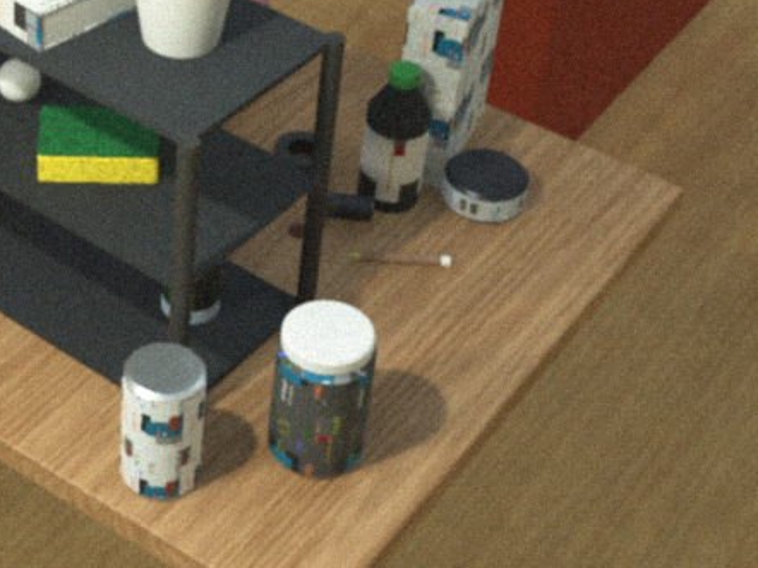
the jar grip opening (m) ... 0.08
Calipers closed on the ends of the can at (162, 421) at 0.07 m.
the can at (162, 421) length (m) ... 0.07
